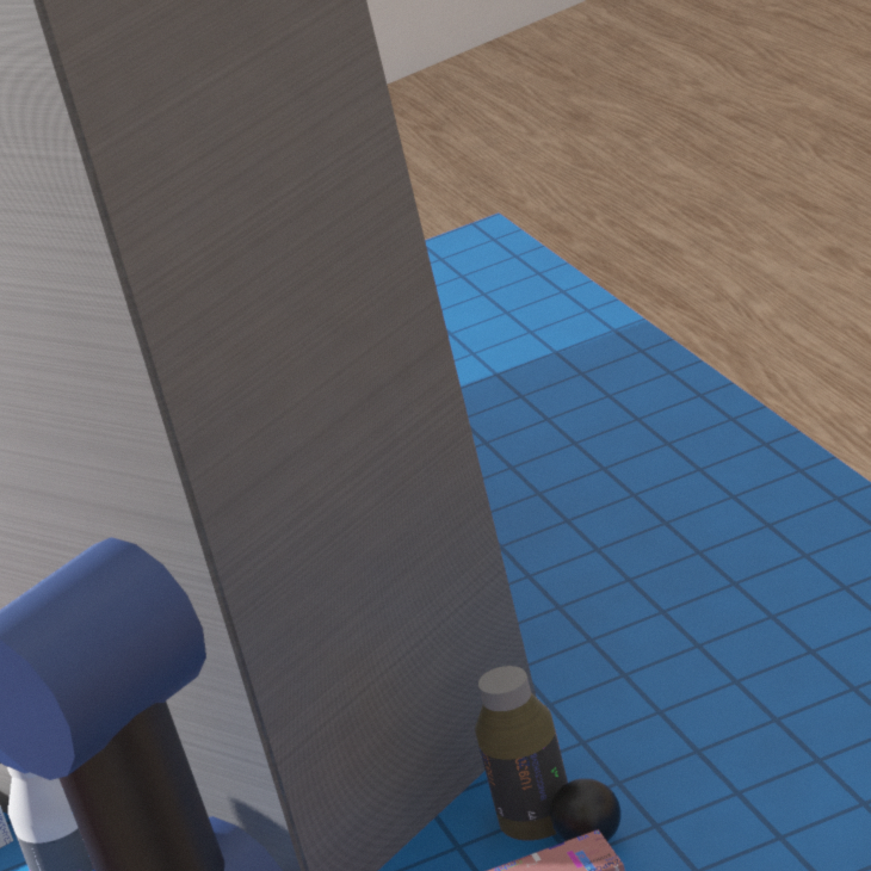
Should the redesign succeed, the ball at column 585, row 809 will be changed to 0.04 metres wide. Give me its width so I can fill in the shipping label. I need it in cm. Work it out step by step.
Depth ≈ 150.6 cm
Endpoints: (550, 810), (619, 808)
Apparent span = sqrt((619 - 550)^2 + (810 - 808)^2) = 69 px
Focal length ≈ 2490 px
Actual span = depth * apparent span / focal length = 150.6 * 69 / 2490 = 4.2 cm
